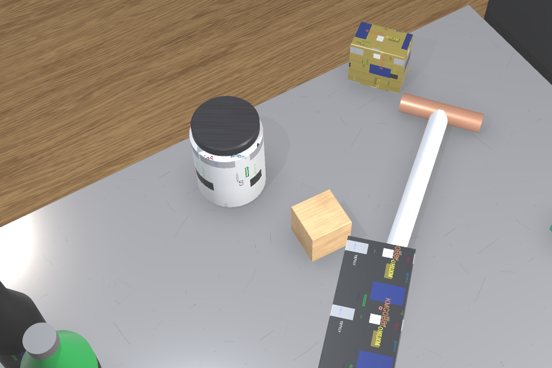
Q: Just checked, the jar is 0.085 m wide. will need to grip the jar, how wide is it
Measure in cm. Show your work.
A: Real size = 8.5 cm (from the question)
So the width is 8.5 cm.
